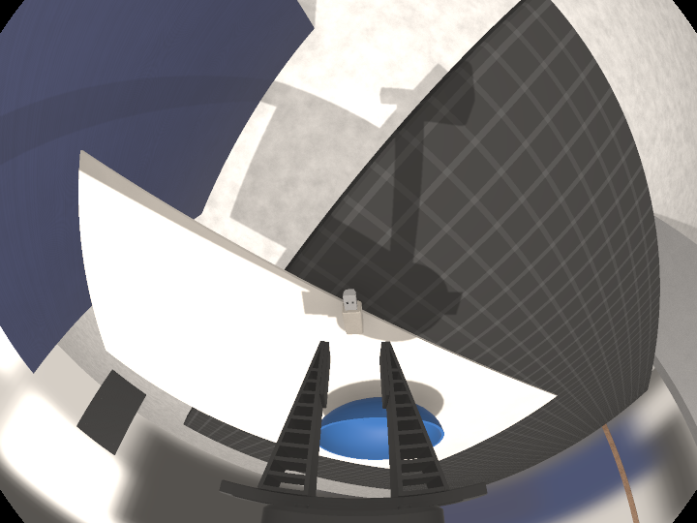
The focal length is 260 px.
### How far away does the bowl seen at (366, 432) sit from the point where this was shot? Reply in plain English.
The bowl seen at (366, 432) is at a depth of 270 mm.

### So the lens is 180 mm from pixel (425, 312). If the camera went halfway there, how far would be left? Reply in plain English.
Going by the figure you gave, it's 90 mm.

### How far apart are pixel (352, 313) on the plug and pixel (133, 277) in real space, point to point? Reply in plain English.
A string stretched from pixel (352, 313) on the plug to pixel (133, 277) would measure 206 mm.

